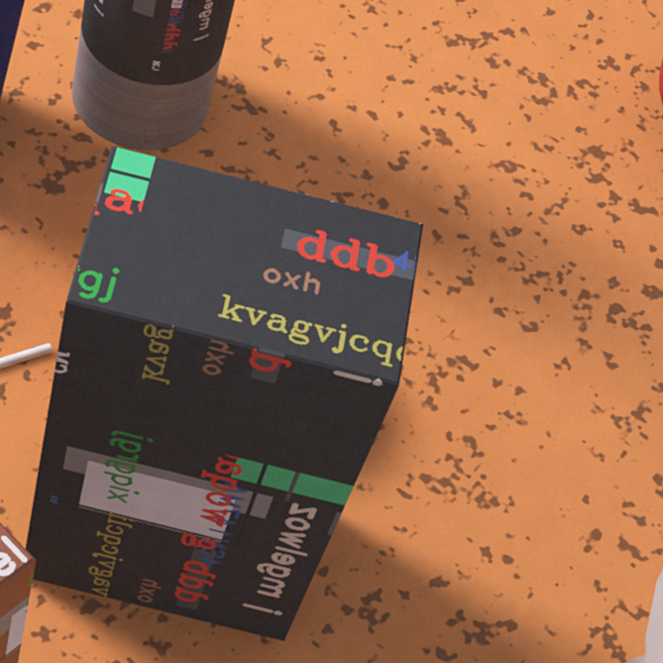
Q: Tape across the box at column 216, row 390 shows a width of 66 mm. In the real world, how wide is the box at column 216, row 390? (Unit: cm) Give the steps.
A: Physical span ≈ 6.6 cm (your figure)
No estimate is needed, so the answer is 6.6 cm.
